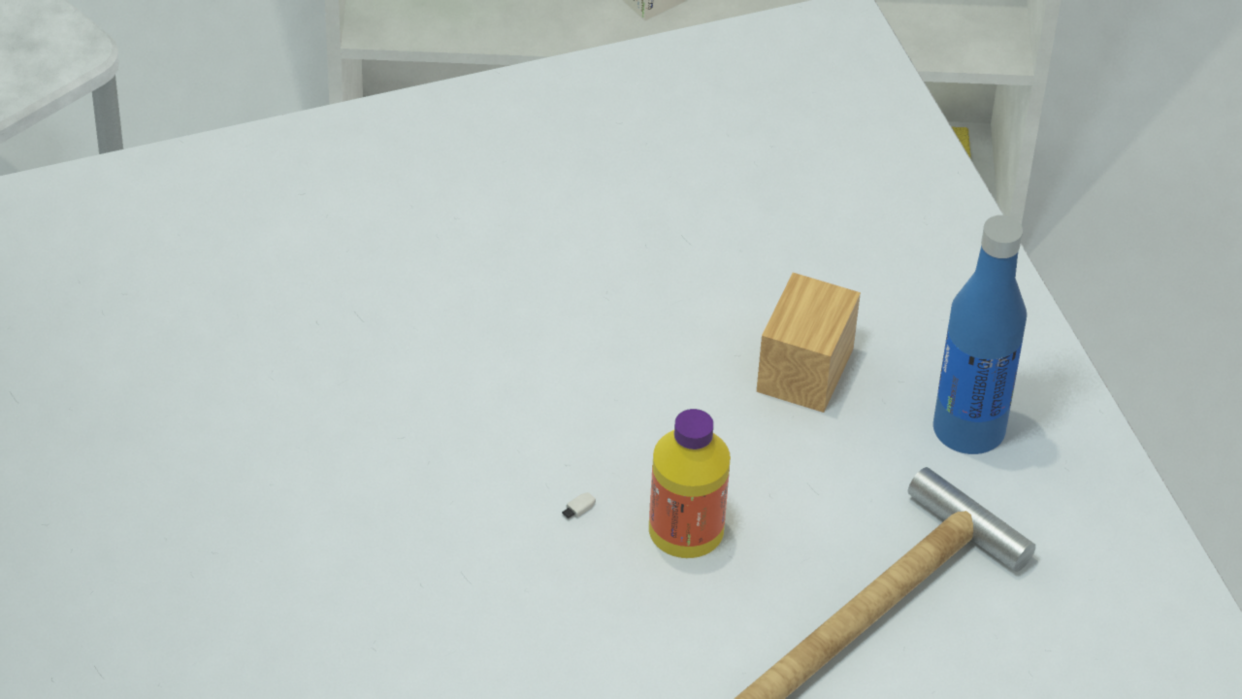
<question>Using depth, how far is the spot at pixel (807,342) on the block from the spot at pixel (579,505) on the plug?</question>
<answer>23 centimetres</answer>
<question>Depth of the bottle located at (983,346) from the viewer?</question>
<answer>259 centimetres</answer>
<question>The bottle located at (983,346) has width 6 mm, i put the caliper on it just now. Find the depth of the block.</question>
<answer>267 centimetres</answer>
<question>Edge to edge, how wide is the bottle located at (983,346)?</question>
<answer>I think there's been a mix-up: it looks like 6 centimetres, not 6 mm.</answer>
